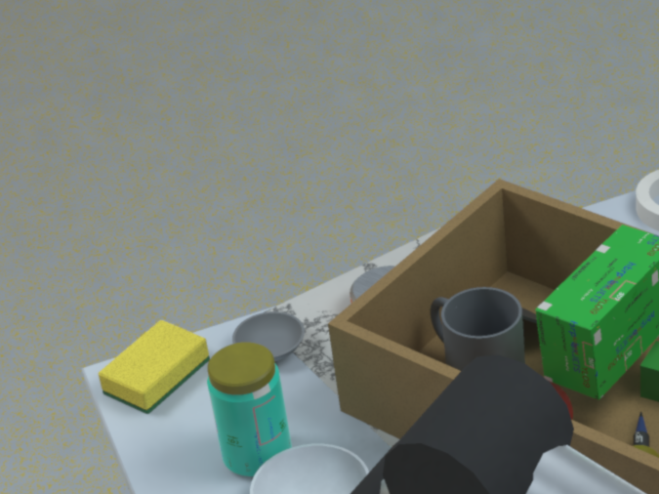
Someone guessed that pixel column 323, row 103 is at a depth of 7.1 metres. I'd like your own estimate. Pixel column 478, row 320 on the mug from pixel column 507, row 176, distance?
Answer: From pixel column 478, row 320 on the mug to pixel column 507, row 176 it is 1.4 metres.
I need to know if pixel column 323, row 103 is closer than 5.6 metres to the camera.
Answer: yep
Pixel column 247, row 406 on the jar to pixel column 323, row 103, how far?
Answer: The 3D distance between pixel column 247, row 406 on the jar and pixel column 323, row 103 comes to 1.9 metres.
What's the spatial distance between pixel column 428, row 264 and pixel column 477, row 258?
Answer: A straight line from pixel column 428, row 264 to pixel column 477, row 258 would be 0.1 metres long.
